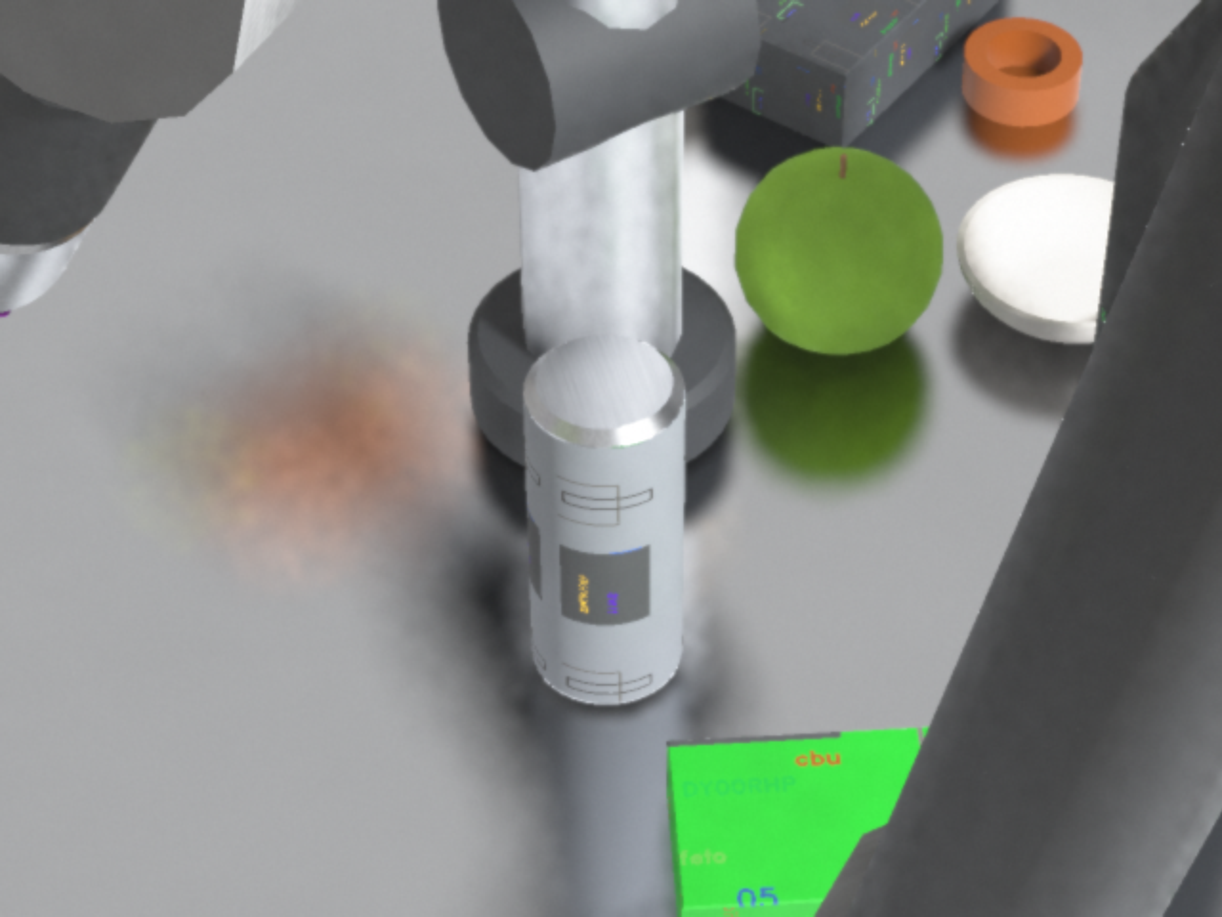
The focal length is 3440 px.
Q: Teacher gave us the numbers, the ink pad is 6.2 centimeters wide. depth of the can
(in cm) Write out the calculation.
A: True size ≈ 5.2 cm
Edge pixels: (527, 519), (682, 519)
Size in the image = 682 - 527 = 155 px
Distance = focal length × true size / size in the image = 3440 × 5.2 / 155 = 115.4 cm
